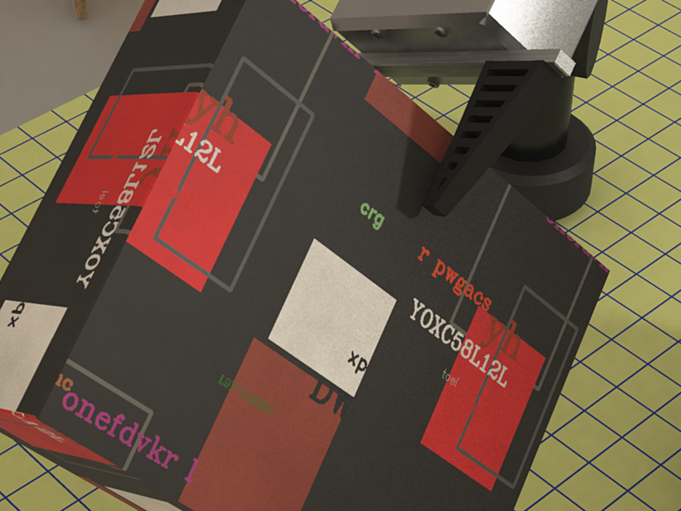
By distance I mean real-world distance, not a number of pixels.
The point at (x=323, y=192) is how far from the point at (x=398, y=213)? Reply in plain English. Looks like 3.3 cm.
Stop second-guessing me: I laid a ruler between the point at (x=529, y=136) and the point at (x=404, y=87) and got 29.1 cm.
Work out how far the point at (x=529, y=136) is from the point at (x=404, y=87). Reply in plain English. I get 29.1 cm.
